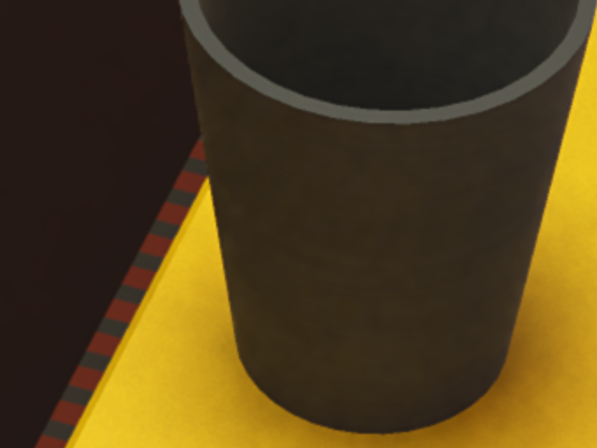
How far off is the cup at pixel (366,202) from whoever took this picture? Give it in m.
0.72 metres
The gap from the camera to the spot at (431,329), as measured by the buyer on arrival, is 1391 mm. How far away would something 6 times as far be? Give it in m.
8.346 metres
